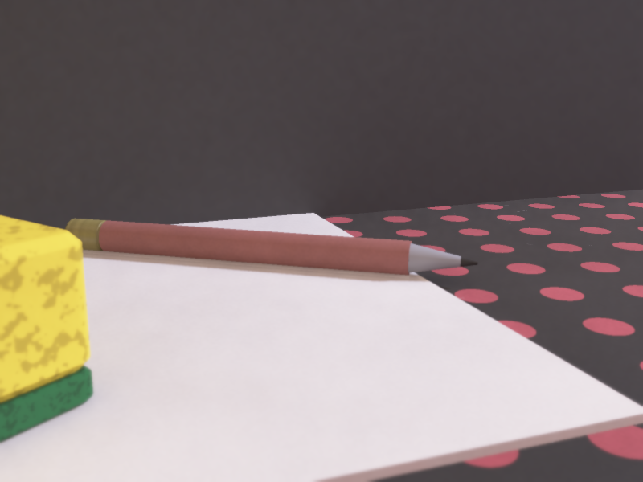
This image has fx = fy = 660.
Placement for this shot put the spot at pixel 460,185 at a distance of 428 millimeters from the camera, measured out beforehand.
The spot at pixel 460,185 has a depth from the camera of 428 millimeters.
